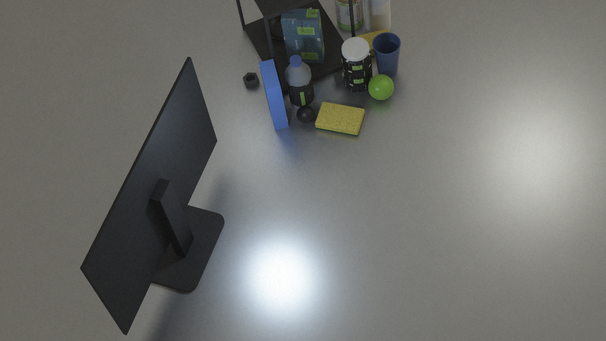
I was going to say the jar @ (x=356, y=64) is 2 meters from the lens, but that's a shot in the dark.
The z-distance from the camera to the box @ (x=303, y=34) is 2.5 meters.
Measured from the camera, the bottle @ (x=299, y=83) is 2.5 meters away.
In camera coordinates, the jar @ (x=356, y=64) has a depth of 2.5 meters.
